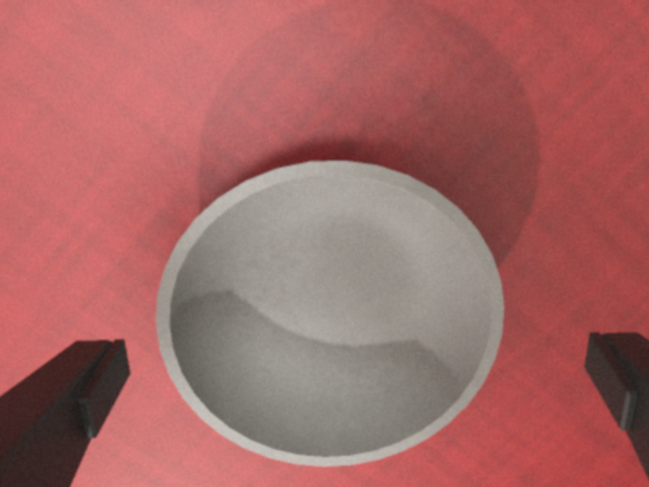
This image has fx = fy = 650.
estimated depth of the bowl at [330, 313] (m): 0.167
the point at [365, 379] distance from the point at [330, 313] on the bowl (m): 0.022
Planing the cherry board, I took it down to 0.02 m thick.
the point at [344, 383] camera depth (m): 0.175
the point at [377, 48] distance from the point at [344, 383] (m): 0.087
